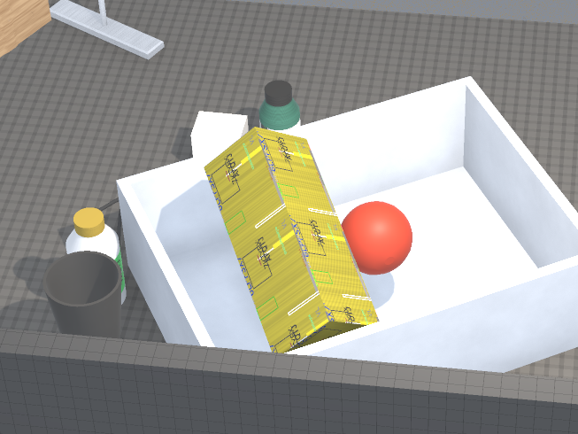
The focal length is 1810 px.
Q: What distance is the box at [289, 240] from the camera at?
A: 1.69m
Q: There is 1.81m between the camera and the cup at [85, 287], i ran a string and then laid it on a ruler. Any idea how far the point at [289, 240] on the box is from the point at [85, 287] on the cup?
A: 0.24m
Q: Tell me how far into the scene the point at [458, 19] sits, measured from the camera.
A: 2.2m
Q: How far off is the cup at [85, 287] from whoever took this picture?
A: 1.81m
